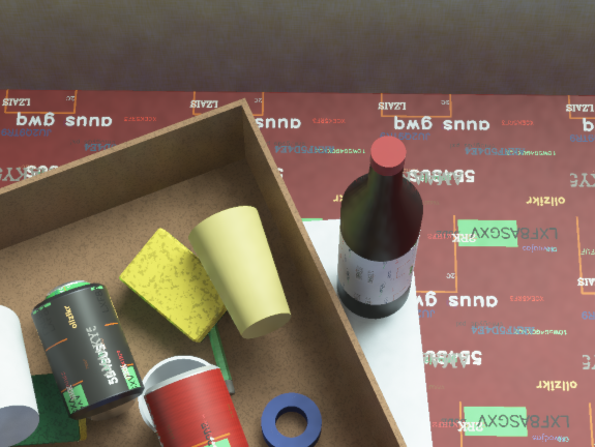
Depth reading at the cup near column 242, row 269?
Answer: 1.47 m.
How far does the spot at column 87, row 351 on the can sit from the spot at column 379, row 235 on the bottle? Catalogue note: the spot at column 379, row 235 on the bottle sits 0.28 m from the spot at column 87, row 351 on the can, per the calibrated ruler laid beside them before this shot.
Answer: 0.28 m.
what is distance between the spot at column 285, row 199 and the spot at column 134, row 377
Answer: 0.23 m.
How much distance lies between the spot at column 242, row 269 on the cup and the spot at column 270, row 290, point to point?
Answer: 0.03 m.
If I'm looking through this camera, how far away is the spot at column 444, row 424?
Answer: 1.51 m.
